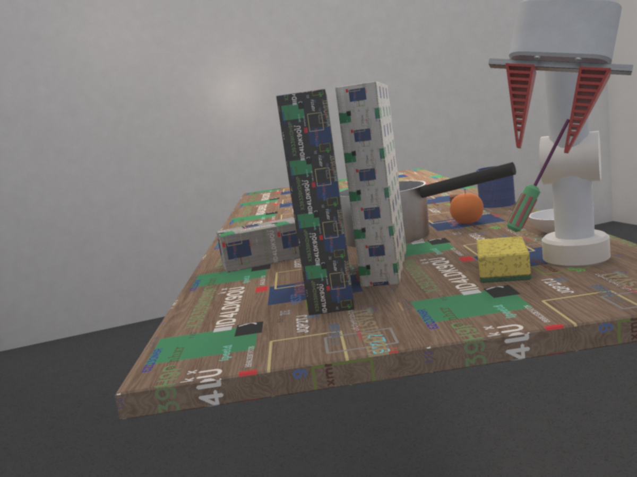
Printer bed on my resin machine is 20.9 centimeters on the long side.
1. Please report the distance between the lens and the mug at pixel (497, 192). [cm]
approx. 127.2 cm
